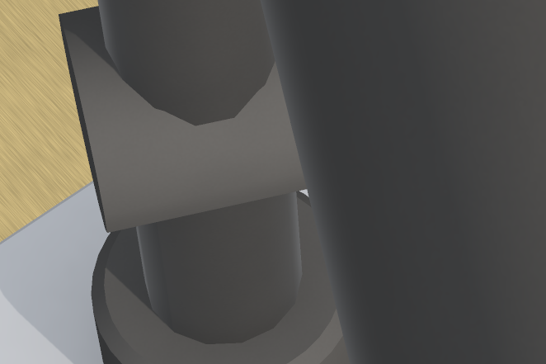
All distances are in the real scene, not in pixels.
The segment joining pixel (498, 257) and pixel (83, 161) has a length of 166.1 centimeters.
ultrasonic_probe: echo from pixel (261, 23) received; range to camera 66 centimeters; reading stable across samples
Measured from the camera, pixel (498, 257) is 27.1 centimeters away.
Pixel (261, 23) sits 66 centimeters from the camera.
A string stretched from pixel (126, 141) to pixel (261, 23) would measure 4.6 centimeters.
